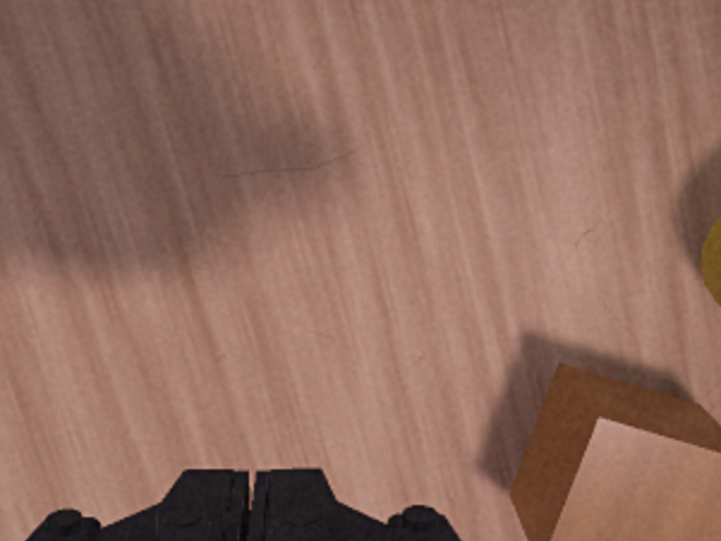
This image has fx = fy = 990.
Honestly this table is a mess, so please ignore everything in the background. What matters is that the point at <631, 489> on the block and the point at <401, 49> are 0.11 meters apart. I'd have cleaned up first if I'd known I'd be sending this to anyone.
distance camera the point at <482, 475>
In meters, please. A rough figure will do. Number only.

0.25

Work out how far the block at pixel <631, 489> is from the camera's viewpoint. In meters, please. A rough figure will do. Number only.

0.22

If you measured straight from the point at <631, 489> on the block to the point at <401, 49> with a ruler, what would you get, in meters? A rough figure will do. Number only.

0.11

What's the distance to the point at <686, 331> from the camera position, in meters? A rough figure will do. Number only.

0.25

